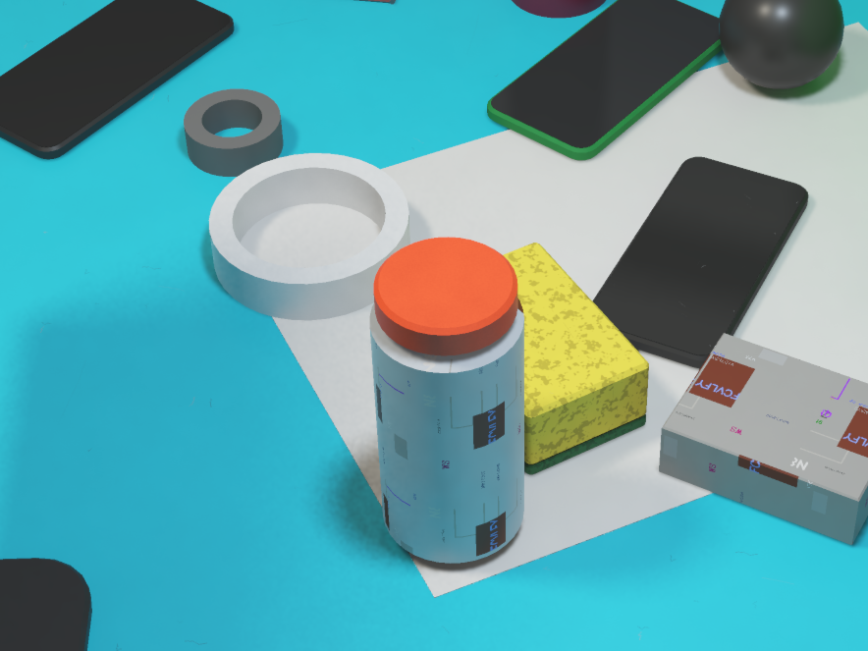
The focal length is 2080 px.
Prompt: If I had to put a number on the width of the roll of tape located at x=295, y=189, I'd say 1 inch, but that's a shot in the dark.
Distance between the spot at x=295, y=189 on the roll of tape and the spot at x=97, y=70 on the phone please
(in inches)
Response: ~6.3 inches

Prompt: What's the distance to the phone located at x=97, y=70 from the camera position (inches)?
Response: I'd estimate 45.3 inches.

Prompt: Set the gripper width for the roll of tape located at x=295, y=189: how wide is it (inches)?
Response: Approximately 3.8 inches.

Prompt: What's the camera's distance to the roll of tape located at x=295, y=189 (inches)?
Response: I'd estimate 41.9 inches.

